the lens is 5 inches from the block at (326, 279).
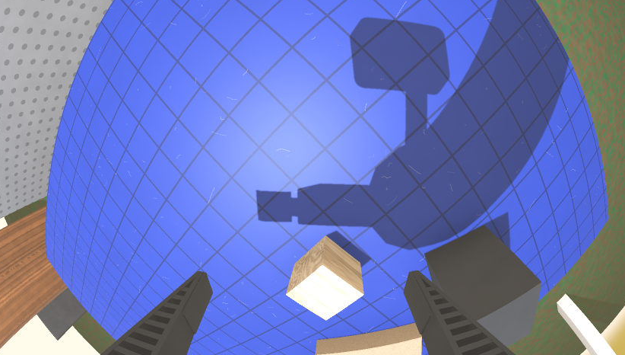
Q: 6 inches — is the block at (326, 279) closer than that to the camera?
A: yes
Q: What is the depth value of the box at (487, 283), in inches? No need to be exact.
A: That's 4 inches.
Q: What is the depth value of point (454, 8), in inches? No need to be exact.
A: It's 4 inches away.
